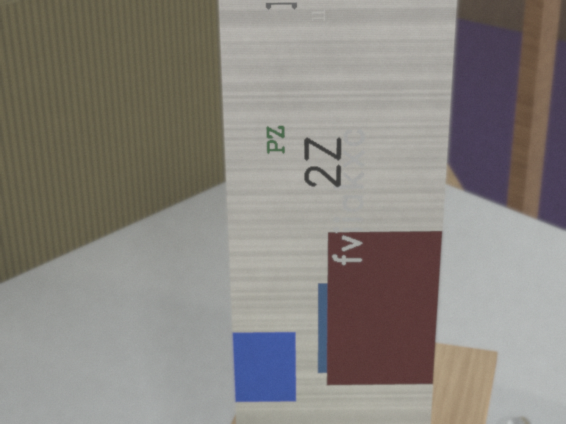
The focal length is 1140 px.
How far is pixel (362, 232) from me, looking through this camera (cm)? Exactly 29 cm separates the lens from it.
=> 29 cm.
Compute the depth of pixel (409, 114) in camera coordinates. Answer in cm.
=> 27.4 cm.
